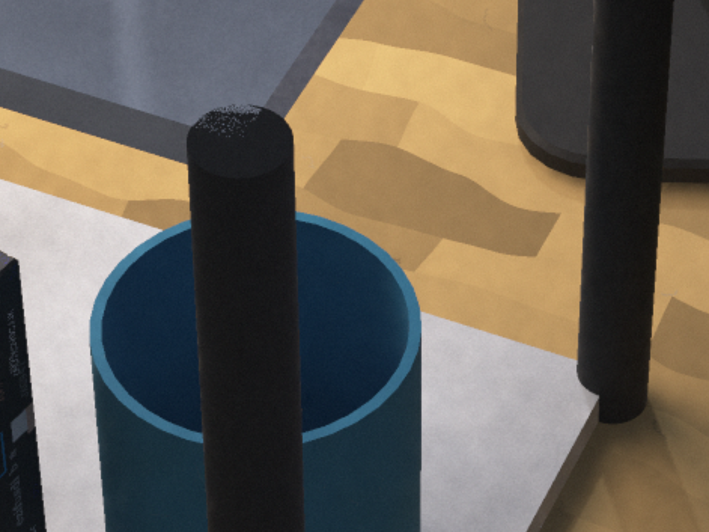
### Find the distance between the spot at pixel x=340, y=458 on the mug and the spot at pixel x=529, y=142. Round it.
Somewhere around 25 cm.

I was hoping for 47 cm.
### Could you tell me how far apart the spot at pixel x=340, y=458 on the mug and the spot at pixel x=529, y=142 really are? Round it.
The distance is about 25 cm.

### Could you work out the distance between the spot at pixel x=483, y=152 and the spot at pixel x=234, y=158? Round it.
Looks like 44 cm.

